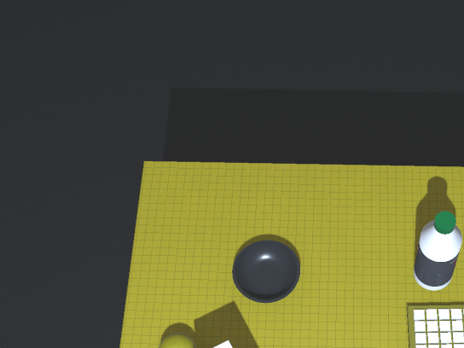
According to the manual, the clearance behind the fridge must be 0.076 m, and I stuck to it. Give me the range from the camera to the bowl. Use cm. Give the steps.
True size ≈ 10.5 cm
Edge pixels: (232, 271), (299, 271)
Apparent size = 299 - 232 = 67 px
Focal length ≈ 890 px
Distance = focal length * true size / apparent size = 890 * 10.5 / 67 = 139.5 cm
